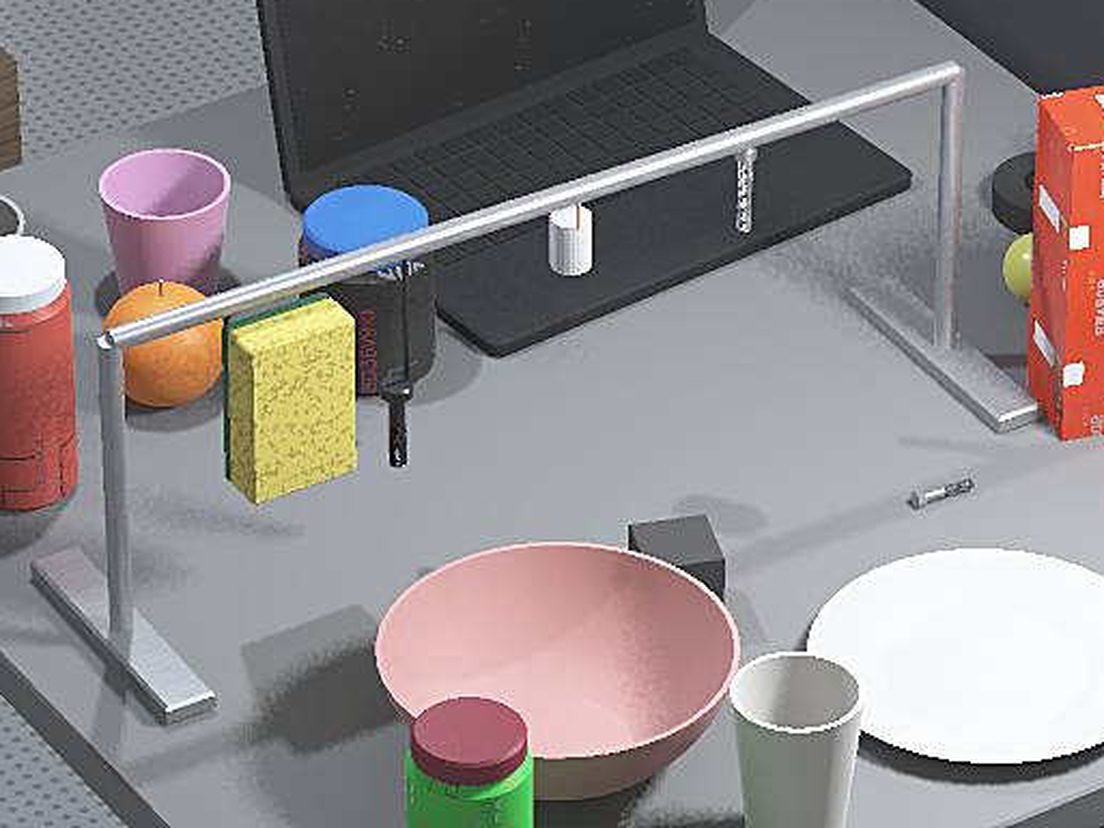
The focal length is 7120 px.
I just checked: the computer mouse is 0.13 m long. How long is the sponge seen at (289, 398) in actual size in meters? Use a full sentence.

The longest visible dimension of the sponge seen at (289, 398) is 0.11 m.

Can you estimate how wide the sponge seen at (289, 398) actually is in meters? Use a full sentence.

The width of the sponge seen at (289, 398) is 0.07 m.

